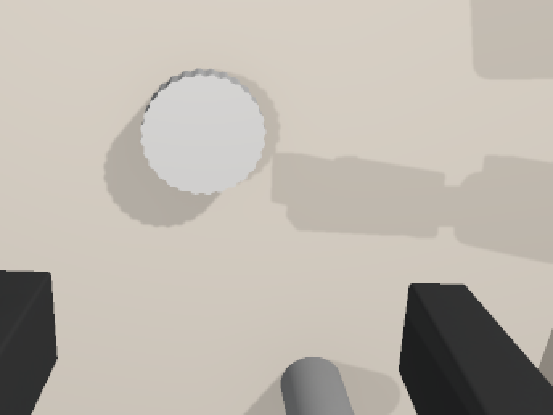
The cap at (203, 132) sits 19 centimetres from the camera.
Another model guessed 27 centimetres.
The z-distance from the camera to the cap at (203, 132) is 19 centimetres.
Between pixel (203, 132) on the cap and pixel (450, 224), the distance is 11 centimetres.
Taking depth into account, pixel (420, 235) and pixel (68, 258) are 14 centimetres apart.
